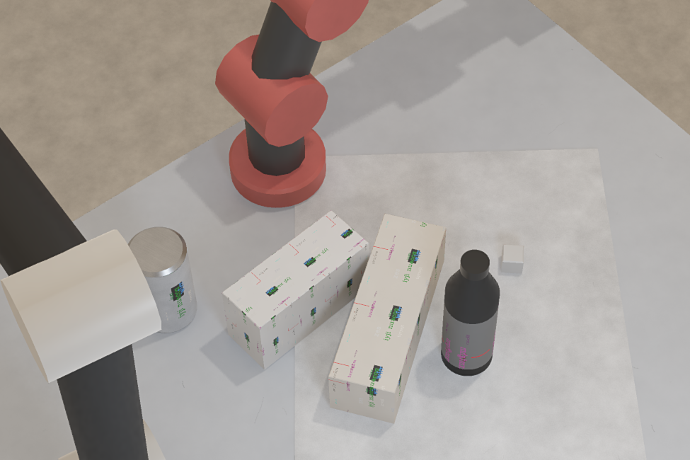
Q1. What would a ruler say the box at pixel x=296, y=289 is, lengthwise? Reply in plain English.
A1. The longest visible dimension of the box at pixel x=296, y=289 is 0.18 metres.

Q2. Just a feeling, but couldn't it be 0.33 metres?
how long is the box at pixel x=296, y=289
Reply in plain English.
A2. The true length of the box at pixel x=296, y=289, not its pixel size, is 0.18 metres.

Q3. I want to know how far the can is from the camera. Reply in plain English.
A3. Measured from the camera, the can is 1.59 metres away.

